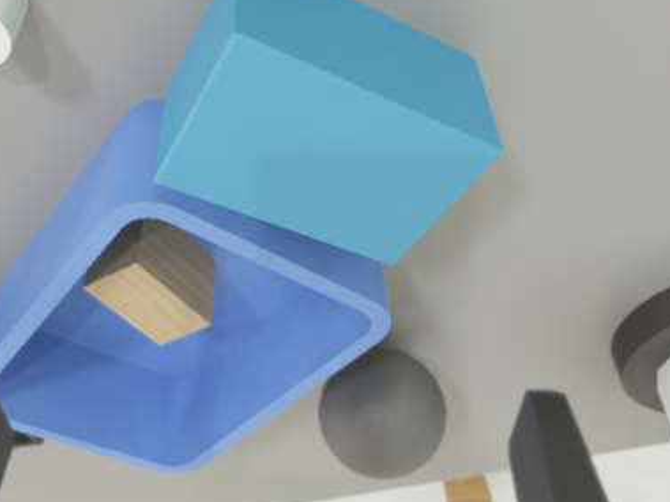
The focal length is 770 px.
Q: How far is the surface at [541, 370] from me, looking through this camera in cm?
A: 37.7 centimeters.
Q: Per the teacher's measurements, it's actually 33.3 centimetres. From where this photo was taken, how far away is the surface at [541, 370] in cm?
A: 33.3 centimeters.
